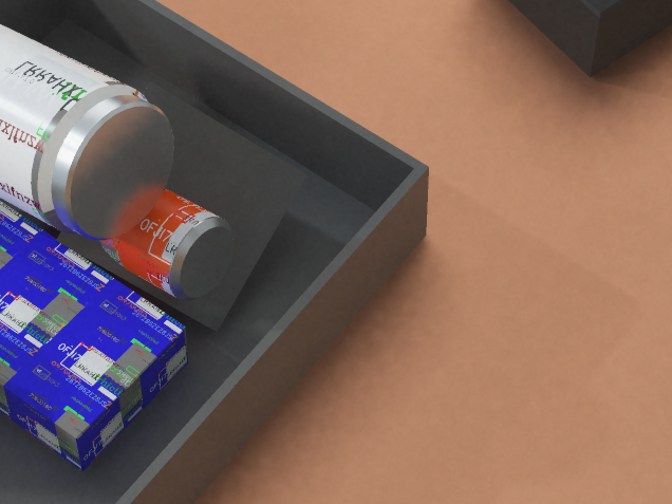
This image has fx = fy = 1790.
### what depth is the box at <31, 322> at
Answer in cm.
The distance between the lens and the box at <31, 322> is 103.5 centimetres.

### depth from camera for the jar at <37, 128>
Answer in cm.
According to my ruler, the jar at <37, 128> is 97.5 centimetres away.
Along the camera's viewing axis, the jar at <37, 128> is 97.5 centimetres out.

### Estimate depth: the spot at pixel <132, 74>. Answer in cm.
The camera sees the spot at pixel <132, 74> at a depth of 118.1 centimetres.

